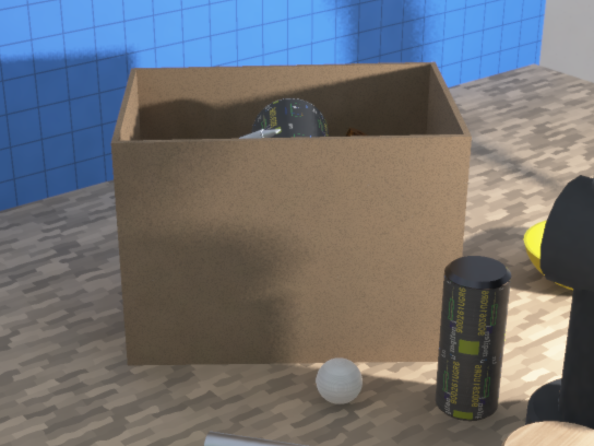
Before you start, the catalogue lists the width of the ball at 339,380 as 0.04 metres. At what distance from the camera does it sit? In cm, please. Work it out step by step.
Physical size = 4.0 cm, as given
Edges: (323, 397), (355, 365)
Apparent size = sqrt((355 - 323)^2 + (397 - 365)^2) = 45 px
Focal length ≈ 1140 px
Depth = focal length * physical size / apparent size = 1140 * 4.0 / 45 = 101.3 cm
